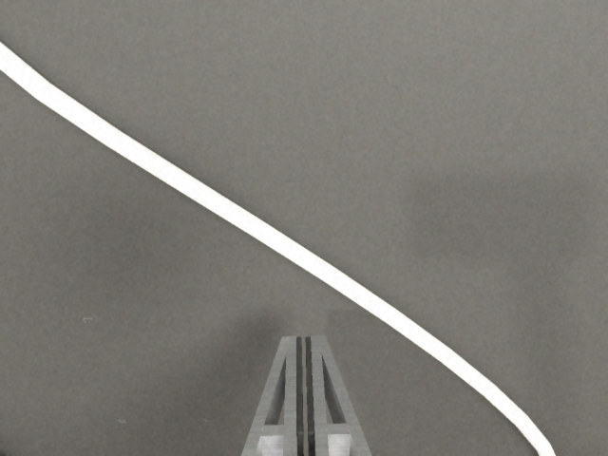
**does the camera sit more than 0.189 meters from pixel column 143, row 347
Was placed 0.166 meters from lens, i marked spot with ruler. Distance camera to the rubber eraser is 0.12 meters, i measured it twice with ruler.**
No.

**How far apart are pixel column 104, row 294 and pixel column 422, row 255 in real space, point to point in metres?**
0.109

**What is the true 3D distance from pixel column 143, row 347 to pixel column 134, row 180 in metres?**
0.066

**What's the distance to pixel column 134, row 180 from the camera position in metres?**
0.137

